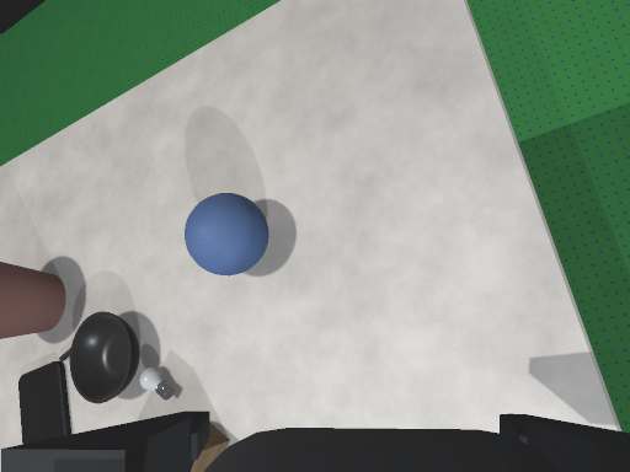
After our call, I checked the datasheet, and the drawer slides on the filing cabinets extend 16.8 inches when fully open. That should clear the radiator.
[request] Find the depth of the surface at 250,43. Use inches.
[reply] Along the camera's viewing axis, the surface at 250,43 is 17.2 inches out.
